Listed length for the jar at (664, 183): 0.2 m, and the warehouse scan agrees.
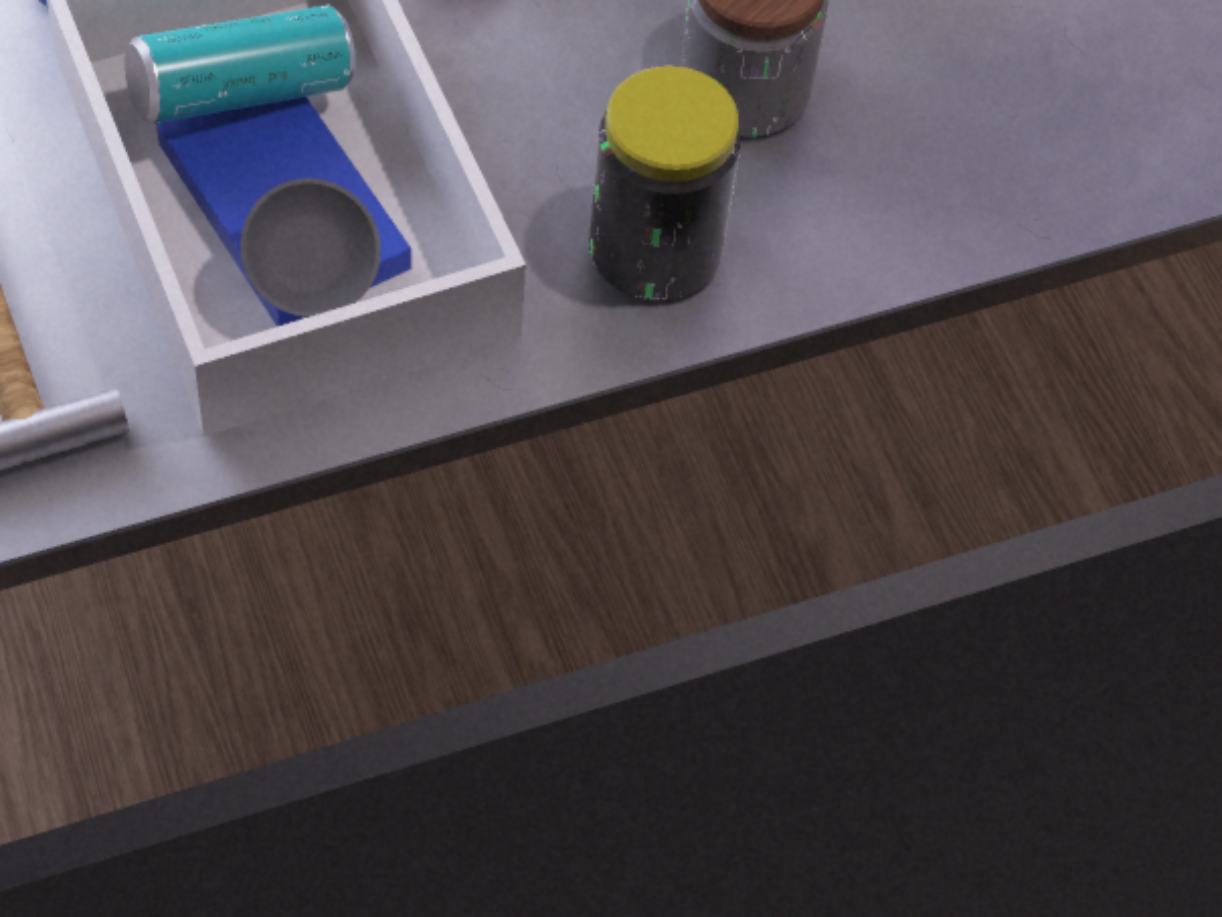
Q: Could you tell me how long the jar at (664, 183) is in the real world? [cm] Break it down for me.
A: True size = 20.0 cm (as stated)
So the length is 20.0 cm.
